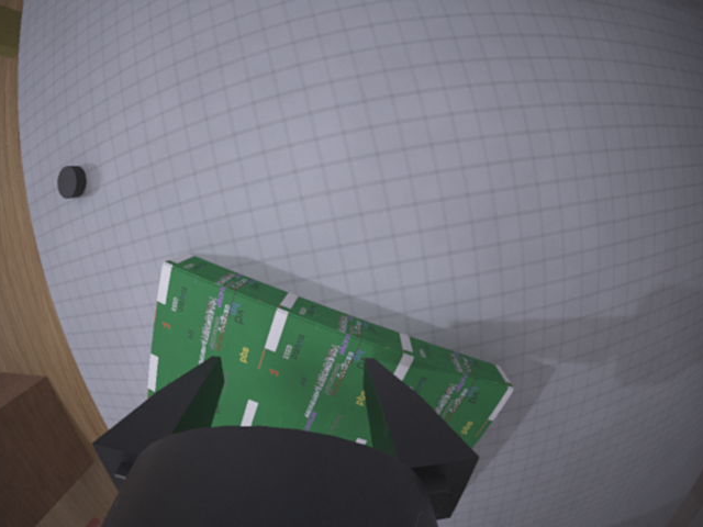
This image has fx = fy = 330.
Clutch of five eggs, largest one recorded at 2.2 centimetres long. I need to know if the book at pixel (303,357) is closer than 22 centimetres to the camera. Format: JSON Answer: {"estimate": true}
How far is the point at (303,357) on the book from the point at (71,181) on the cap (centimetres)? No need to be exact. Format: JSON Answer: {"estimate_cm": 21}
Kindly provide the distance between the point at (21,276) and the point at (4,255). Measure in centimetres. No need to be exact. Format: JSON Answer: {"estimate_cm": 16}
